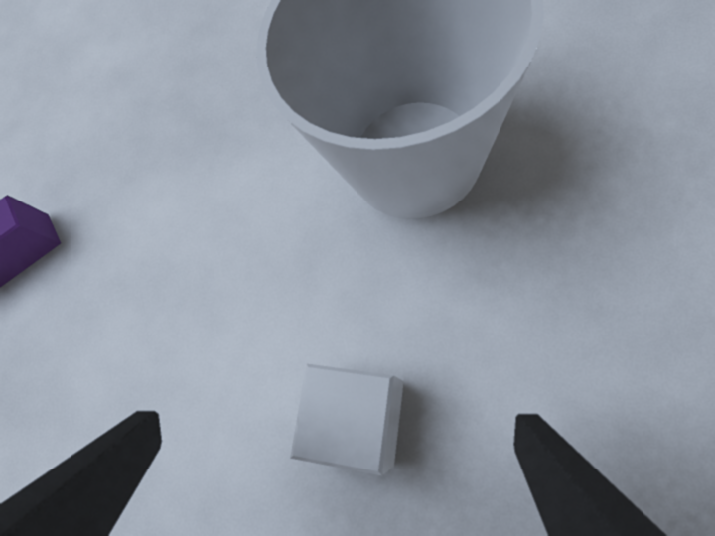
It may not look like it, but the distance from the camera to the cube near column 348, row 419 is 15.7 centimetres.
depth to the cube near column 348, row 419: 15.7 centimetres
